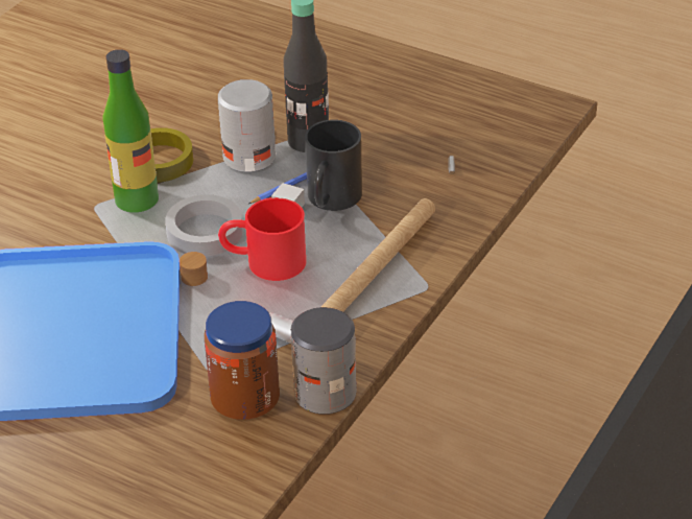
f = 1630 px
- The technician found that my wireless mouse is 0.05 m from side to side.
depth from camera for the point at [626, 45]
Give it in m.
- Around 3.77 m.
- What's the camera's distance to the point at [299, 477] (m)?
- It's 1.84 m away.
